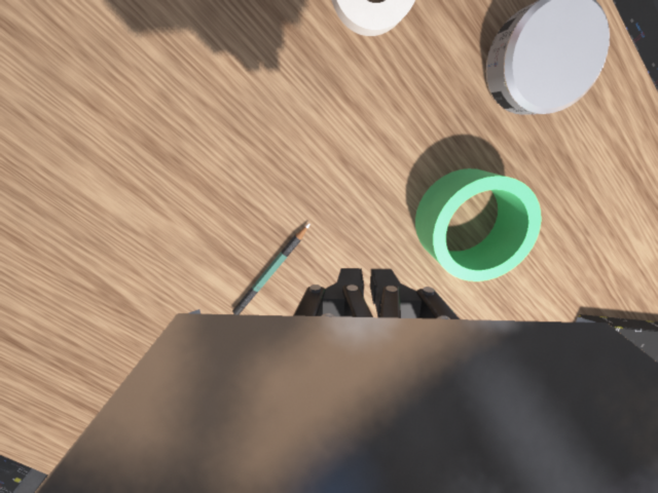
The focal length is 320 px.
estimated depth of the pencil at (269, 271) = 32.3 centimeters
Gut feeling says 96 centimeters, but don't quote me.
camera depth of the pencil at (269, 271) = 32.3 centimeters
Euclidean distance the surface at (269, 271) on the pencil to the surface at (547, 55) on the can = 29.8 centimeters
